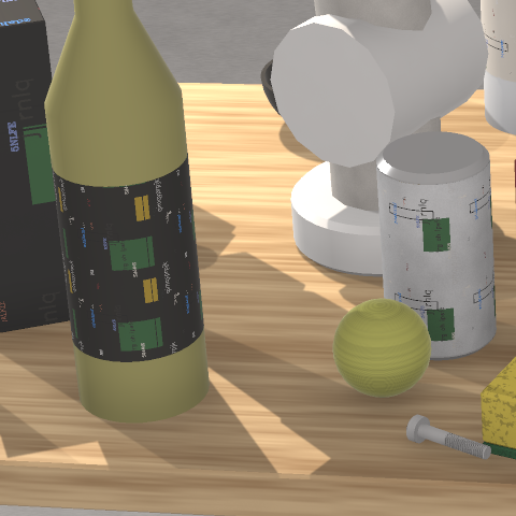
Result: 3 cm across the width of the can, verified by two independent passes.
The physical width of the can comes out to 3 cm.
